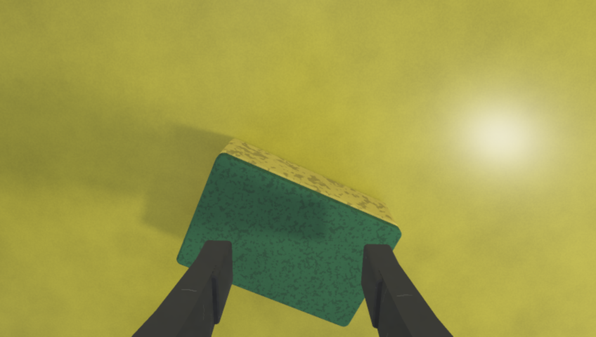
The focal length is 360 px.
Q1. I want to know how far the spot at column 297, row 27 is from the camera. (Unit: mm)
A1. 165mm.

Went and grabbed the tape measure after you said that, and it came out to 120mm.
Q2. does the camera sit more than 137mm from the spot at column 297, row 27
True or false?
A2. False

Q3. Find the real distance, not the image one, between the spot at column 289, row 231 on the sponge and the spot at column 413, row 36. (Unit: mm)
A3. I get 76mm.

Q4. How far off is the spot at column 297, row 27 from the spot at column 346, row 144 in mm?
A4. Straight line: 43mm.

